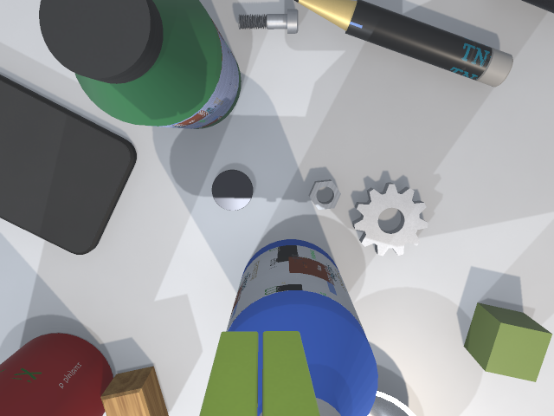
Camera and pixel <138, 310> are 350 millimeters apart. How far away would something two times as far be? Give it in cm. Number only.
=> 70
